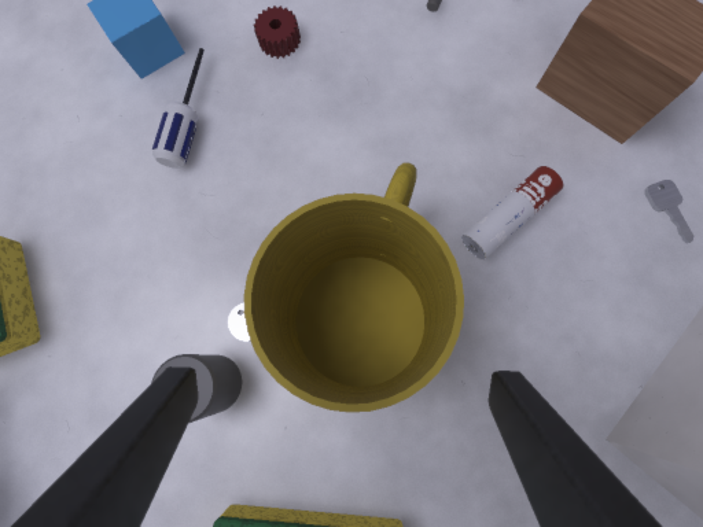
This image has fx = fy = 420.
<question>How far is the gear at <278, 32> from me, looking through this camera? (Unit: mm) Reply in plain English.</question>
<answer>The depth of the gear at <278, 32> is 305 millimeters.</answer>
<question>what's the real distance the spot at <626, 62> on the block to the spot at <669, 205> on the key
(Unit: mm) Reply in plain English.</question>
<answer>As the crow flies, the spot at <626, 62> on the block to the spot at <669, 205> on the key is 98 millimeters.</answer>
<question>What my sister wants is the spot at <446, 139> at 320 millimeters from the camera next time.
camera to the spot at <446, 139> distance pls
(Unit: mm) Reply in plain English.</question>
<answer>Along the camera's viewing axis, the spot at <446, 139> is 299 millimeters out.</answer>
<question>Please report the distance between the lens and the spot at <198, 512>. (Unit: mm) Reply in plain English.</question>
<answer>Measured from the camera, the spot at <198, 512> is 253 millimeters away.</answer>
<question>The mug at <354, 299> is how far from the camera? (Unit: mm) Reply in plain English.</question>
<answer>Measured from the camera, the mug at <354, 299> is 272 millimeters away.</answer>
